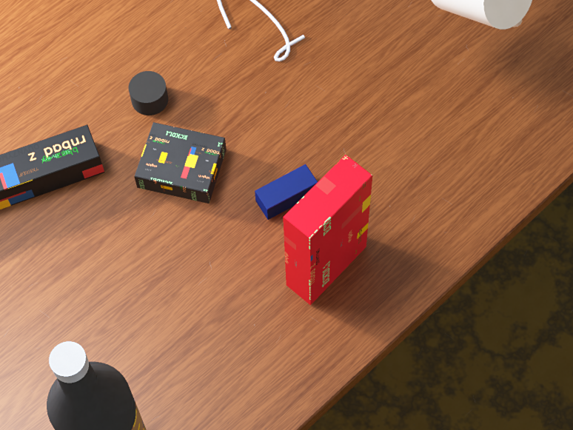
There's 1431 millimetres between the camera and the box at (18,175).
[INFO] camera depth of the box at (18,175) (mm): 1431
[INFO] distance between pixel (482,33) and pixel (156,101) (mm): 405
